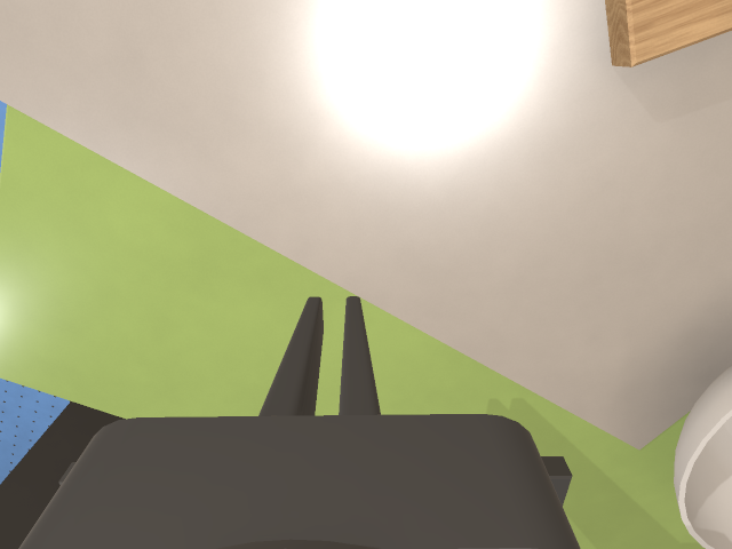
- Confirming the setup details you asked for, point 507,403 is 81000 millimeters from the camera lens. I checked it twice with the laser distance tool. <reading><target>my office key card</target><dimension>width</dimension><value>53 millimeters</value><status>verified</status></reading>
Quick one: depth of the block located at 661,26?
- 162 millimeters.
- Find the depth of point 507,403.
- That 81000 millimeters doesn't fit this picture. I'd estimate 270 millimeters.
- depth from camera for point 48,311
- 244 millimeters.
